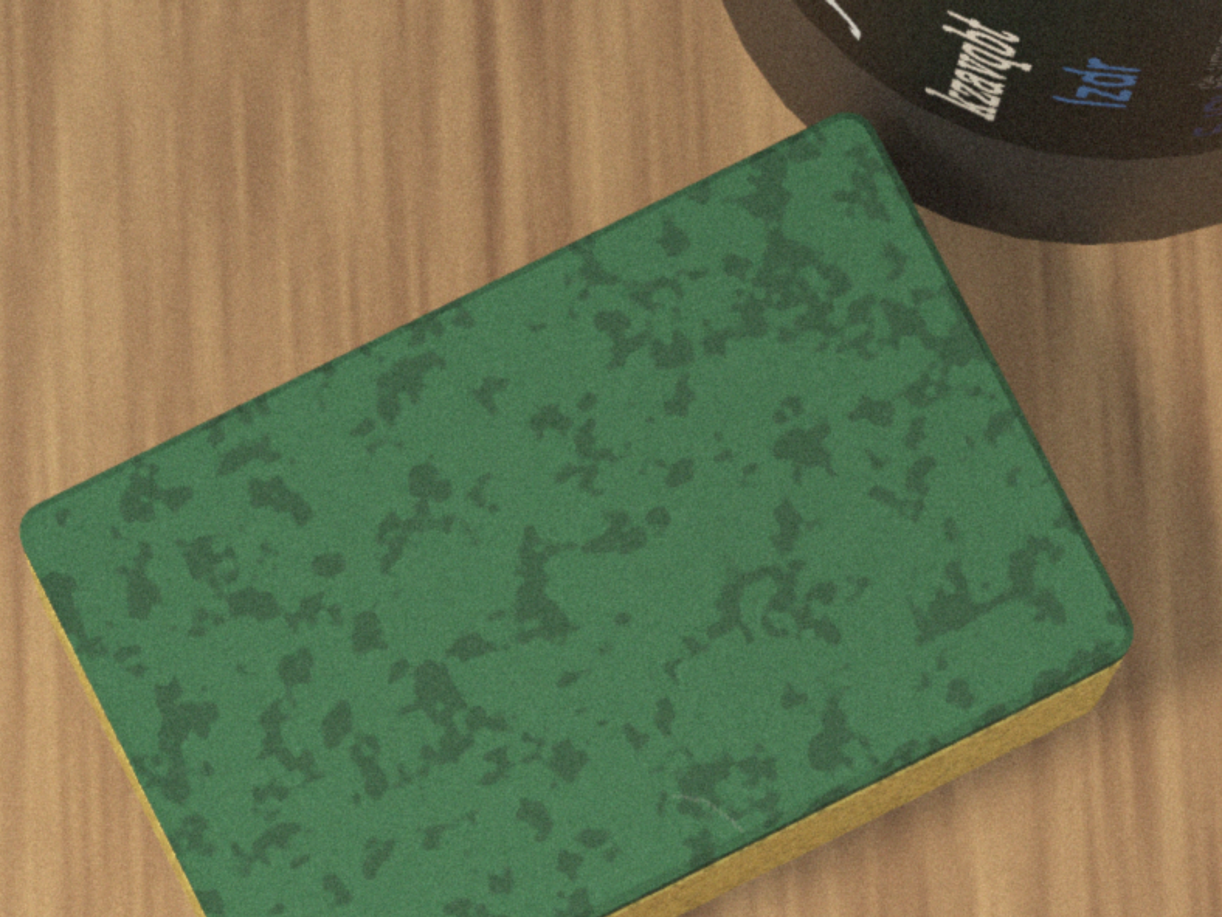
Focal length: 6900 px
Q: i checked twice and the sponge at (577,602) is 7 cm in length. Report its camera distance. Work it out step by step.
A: Physical span ≈ 7.0 cm (from the question)
Edges: (146, 815), (1008, 386)
Apparent span = √((1008 − 146)² + (815 − 386)²) = 963 px
Depth = focal length × physical span / apparent span = 6900 × 7.0 / 963 = 50.2 cm
